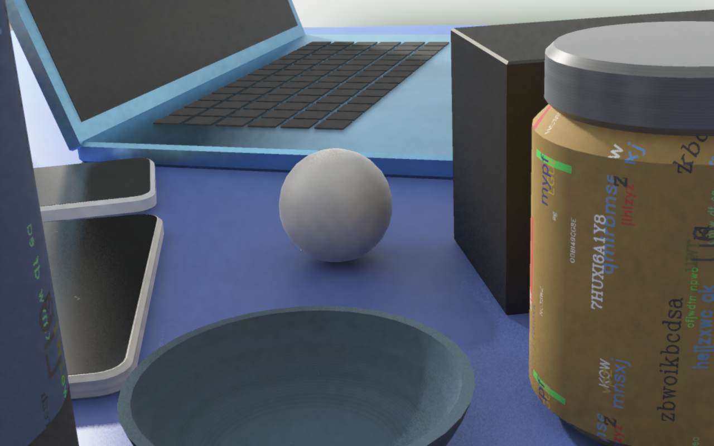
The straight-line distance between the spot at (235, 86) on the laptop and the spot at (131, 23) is 7.7 cm.
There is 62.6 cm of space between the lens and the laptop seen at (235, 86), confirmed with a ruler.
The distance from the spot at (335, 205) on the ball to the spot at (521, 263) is 7.1 cm.
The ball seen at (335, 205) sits 34.5 cm from the camera.
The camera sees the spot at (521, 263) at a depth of 31.3 cm.
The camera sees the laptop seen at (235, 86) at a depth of 62.6 cm.
